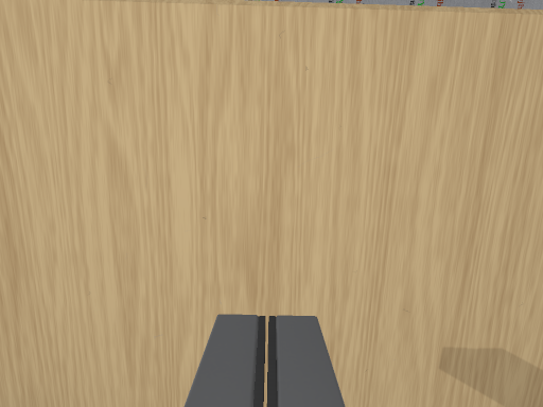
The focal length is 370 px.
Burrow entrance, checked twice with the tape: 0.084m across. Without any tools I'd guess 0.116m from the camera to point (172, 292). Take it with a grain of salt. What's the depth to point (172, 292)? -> 0.138m.
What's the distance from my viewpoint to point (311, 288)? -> 0.137m.
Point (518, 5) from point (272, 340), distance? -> 0.954m.
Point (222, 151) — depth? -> 0.125m.
